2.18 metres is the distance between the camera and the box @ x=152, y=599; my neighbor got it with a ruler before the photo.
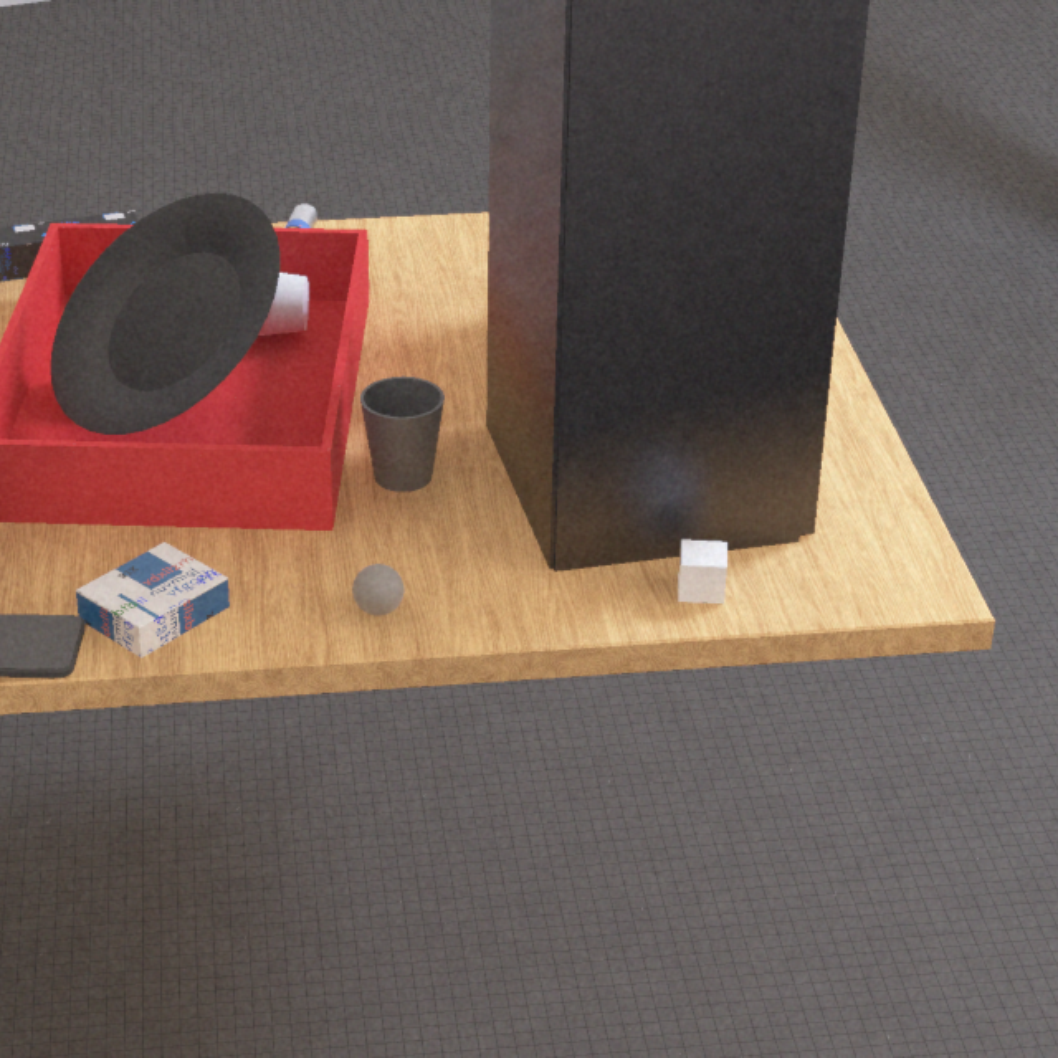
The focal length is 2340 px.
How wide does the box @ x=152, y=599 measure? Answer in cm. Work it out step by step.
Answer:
Distance ≈ 218.0 cm (as stated)
Edges: (98, 630), (207, 567)
Apparent size = √((207 - 98)² + (630 - 567)²) = 126 px
Real size = distance × apparent size / focal length = 218.0 × 126 / 2340 = 11.7 cm
